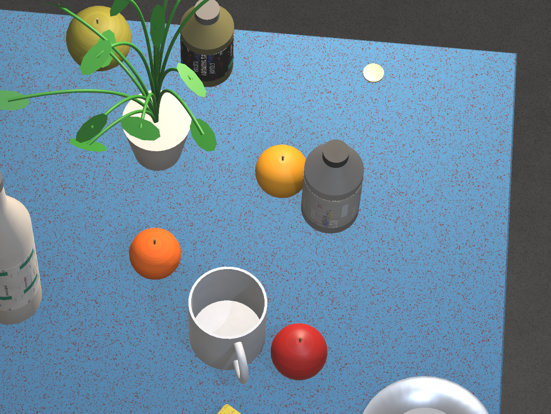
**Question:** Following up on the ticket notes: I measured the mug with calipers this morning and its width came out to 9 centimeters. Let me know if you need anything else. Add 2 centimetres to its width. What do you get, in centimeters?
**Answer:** It works out to 11 centimetres.

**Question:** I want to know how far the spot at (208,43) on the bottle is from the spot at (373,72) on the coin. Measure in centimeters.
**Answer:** It comes to 23 centimetres.

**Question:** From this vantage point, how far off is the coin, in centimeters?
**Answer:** 293 centimetres from the camera.

